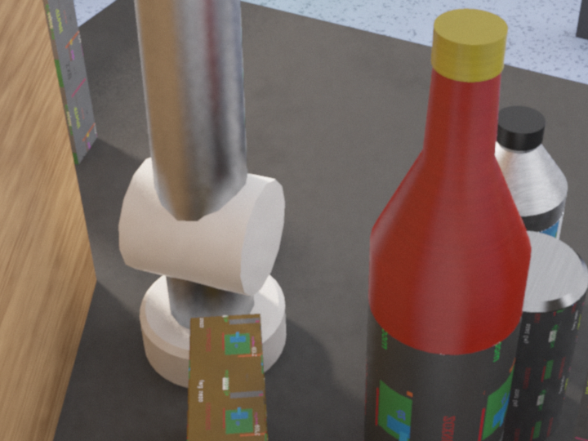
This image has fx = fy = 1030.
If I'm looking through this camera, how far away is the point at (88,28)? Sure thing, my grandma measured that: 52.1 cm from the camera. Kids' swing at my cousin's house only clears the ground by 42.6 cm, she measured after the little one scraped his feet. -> 52.1 cm
